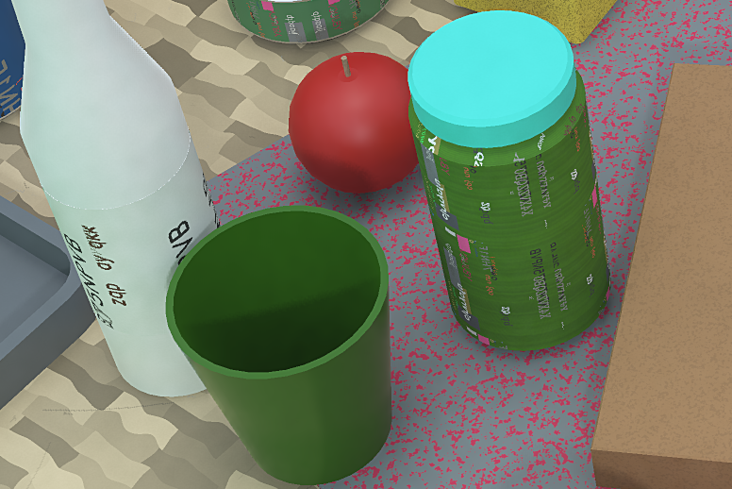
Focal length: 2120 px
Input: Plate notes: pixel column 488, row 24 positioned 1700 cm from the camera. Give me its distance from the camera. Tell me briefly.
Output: I think there's been a mix-up: it looks like 80.2 cm, not 1700 cm.
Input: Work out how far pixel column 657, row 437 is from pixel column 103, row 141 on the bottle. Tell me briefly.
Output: 23.4 cm or so.
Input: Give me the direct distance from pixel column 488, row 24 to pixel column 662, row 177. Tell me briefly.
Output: About 12.5 cm apart.
